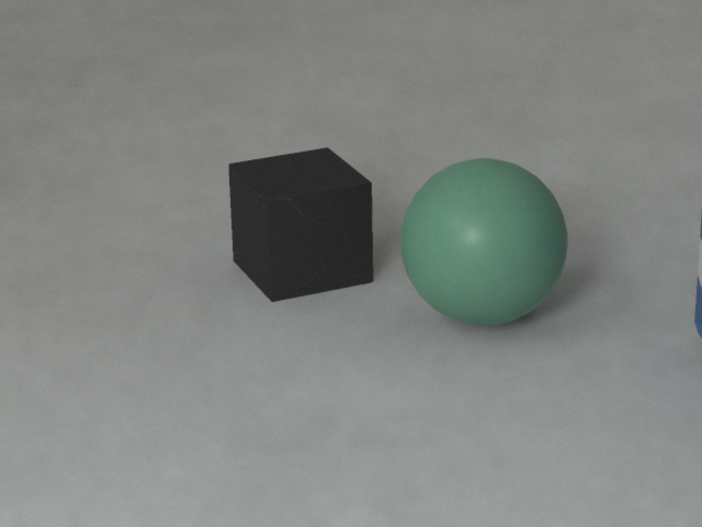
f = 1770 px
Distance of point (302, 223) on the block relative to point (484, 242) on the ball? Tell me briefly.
Somewhere around 6.6 cm.

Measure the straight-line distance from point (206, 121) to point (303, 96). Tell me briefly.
They're about 4.8 cm apart.

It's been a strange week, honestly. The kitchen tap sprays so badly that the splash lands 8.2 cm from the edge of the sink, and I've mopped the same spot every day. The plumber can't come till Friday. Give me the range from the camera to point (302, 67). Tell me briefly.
Looks like 76.4 cm.

